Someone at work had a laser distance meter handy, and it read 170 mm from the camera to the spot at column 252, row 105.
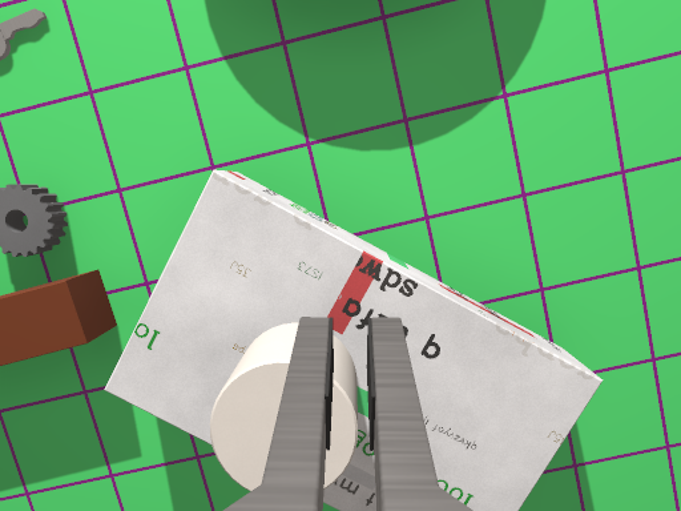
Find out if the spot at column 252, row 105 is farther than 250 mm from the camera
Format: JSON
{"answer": false}
